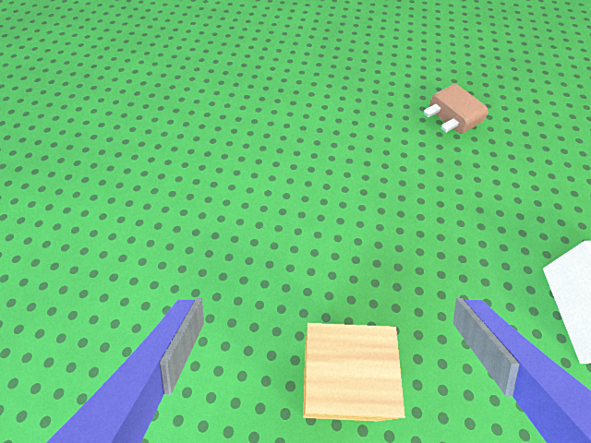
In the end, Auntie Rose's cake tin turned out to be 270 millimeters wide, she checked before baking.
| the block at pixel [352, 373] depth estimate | 167 millimeters |
